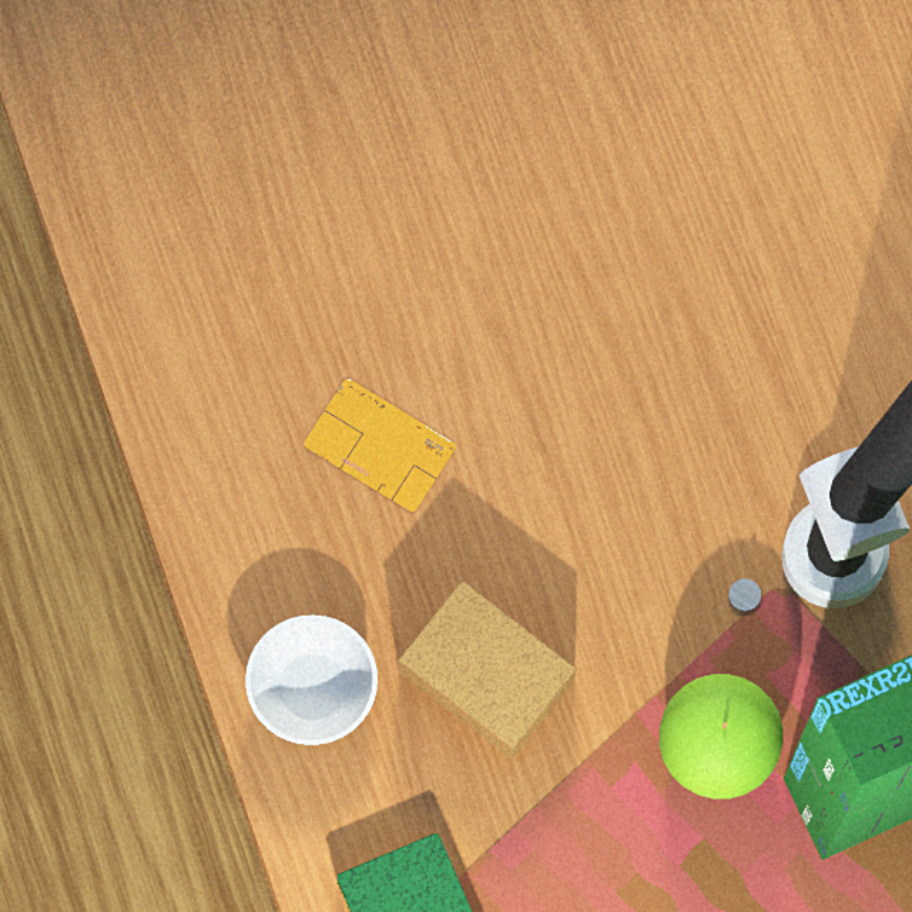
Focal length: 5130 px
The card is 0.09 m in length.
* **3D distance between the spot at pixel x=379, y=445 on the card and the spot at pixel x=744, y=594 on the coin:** 0.27 m
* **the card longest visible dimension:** 0.09 m
